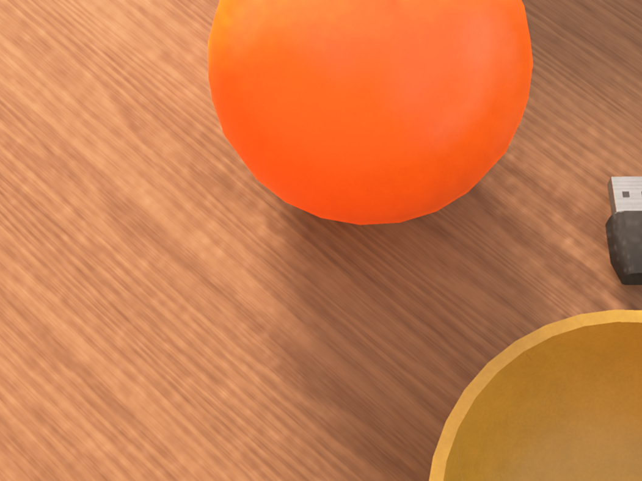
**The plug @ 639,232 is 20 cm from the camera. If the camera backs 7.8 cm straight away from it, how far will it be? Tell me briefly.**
That comes to 27.8 cm.

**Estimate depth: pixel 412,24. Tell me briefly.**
That's 16.5 cm.

